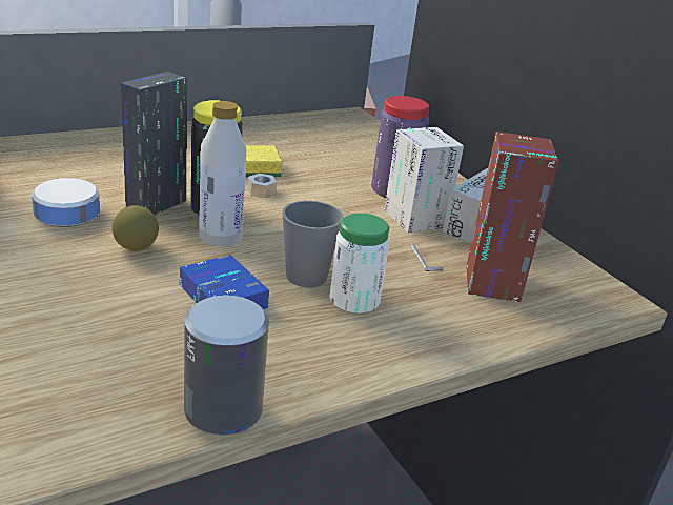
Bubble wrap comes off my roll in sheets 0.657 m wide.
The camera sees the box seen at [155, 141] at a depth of 0.988 m.
